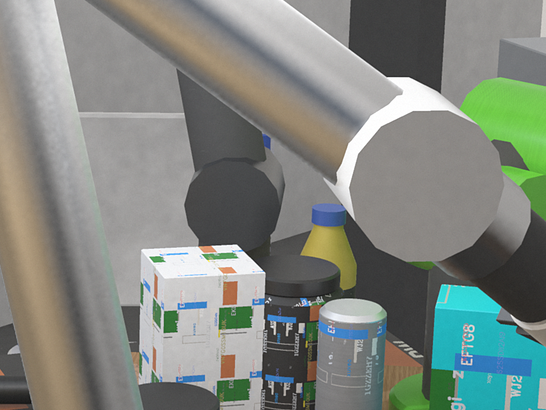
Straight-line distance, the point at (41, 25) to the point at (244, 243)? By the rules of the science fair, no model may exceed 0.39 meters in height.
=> 0.632 meters or so.
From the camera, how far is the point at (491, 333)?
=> Estimated at 1.393 meters.
